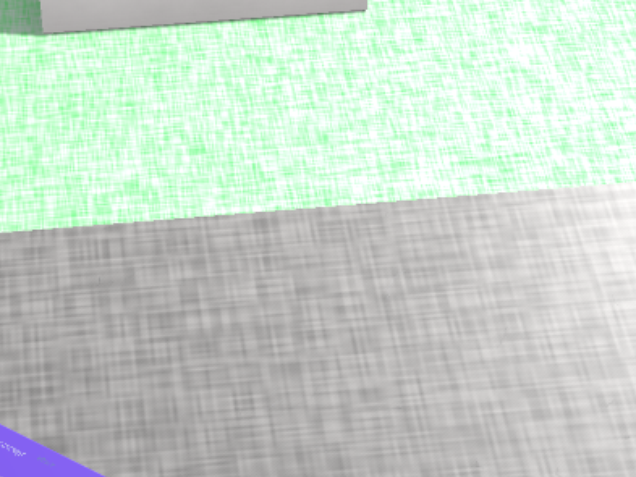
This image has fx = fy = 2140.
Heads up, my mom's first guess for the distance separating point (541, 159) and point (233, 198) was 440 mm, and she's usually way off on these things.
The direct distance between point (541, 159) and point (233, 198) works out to 303 mm.
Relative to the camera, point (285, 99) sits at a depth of 2152 mm.
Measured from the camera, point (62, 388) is 887 mm away.
